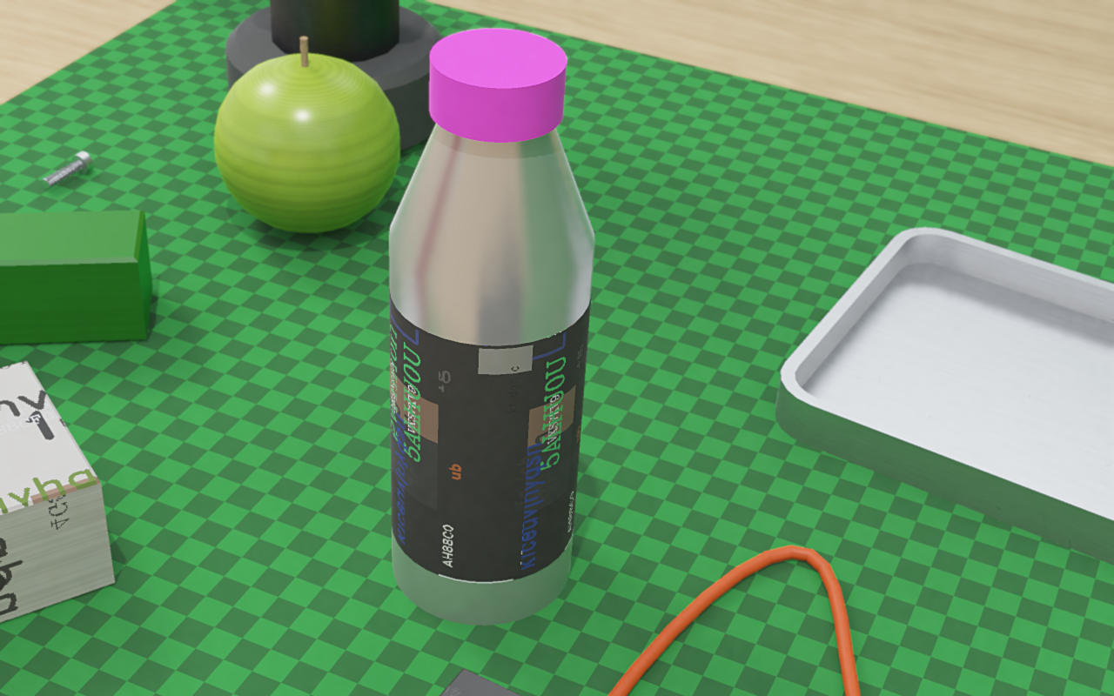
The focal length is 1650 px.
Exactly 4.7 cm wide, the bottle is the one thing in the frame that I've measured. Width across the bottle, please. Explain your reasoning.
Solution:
True size ~ 4.7 cm (given)
There's nothing to calculate: the width is 4.7 cm.
